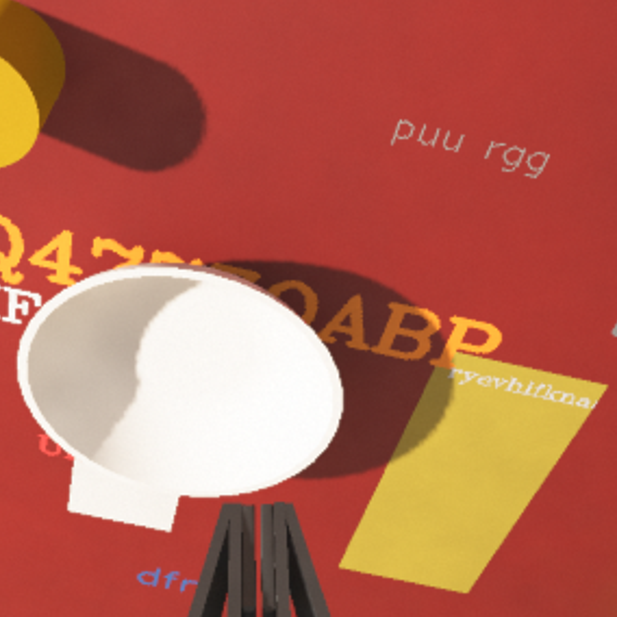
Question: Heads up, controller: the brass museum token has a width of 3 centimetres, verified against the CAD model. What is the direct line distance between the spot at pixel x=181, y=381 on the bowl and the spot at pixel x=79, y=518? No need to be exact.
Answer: 11 centimetres.

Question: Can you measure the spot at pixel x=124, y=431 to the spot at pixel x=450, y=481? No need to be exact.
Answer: 13 centimetres.

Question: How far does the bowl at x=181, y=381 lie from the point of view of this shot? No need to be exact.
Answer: 33 centimetres.

